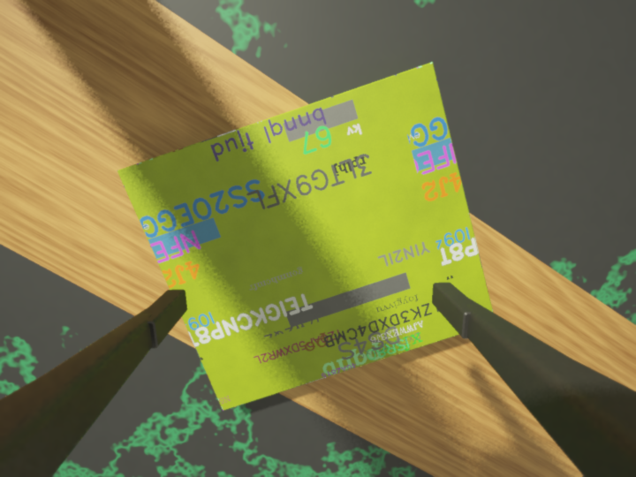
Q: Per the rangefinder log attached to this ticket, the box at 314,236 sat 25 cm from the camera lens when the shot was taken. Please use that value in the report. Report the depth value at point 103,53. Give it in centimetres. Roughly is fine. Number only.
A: 24
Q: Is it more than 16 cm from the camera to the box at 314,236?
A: yes
